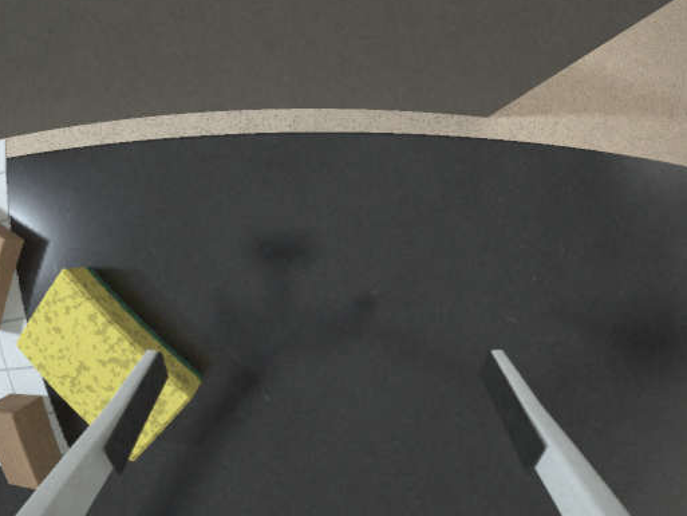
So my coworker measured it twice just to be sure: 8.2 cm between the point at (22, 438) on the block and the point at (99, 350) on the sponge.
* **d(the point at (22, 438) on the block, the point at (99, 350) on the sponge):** 8.2 cm.
